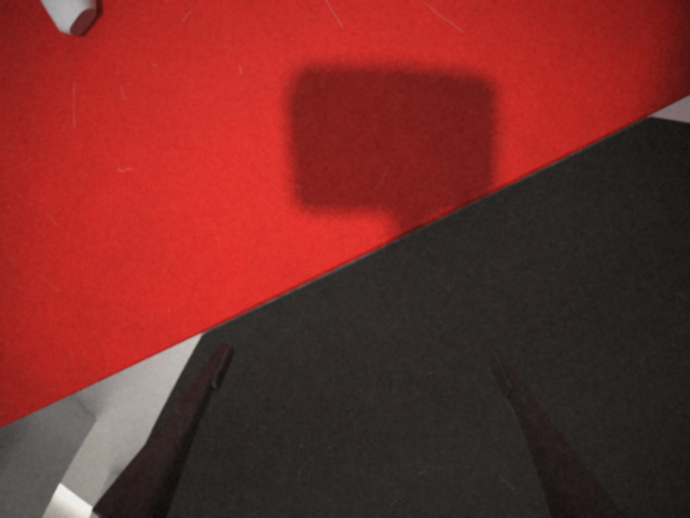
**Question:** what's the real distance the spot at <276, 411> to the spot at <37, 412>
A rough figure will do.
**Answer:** About 171cm, straight-line.

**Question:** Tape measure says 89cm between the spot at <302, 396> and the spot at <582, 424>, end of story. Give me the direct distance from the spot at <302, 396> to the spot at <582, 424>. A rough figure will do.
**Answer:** That's given as 89cm.

